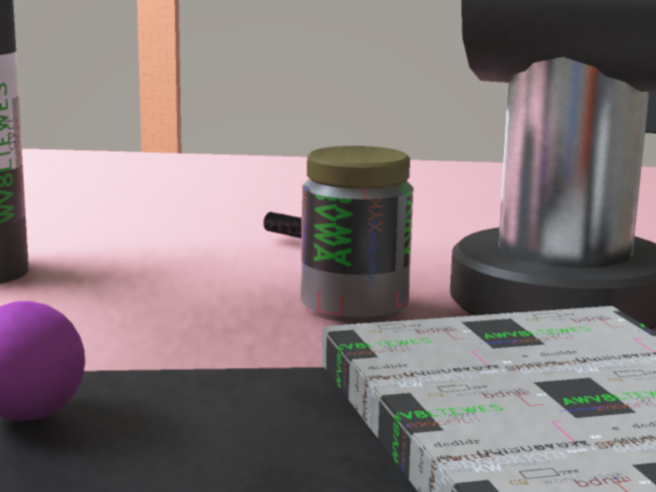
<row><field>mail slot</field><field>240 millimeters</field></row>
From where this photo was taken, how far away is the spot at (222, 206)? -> 991 millimeters.
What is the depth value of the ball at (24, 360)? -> Looks like 510 millimeters.
